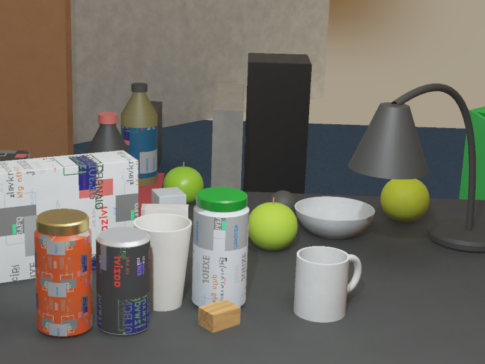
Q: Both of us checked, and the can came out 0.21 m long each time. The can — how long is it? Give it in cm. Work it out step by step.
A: Real size ≈ 21.0 cm (as stated)
No estimate is needed, so the answer is 21.0 cm.
